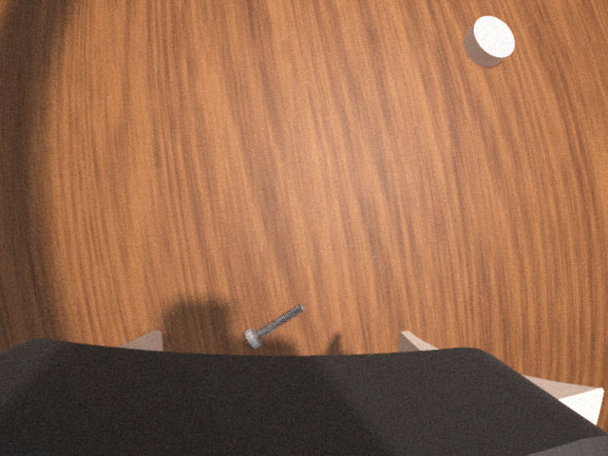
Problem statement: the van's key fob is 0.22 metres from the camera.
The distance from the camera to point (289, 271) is 0.26 metres.
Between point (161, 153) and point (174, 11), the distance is 0.12 metres.
